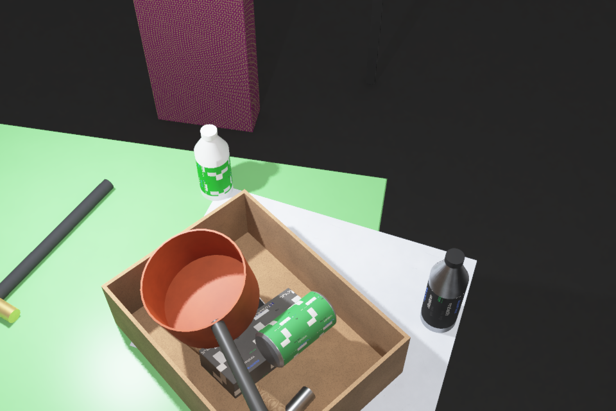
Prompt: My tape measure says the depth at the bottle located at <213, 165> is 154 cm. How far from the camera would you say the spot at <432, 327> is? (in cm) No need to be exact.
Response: 143 cm.

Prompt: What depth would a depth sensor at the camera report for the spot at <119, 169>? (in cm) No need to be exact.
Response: 169 cm.

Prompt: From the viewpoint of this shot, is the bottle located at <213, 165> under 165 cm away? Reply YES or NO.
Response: YES.

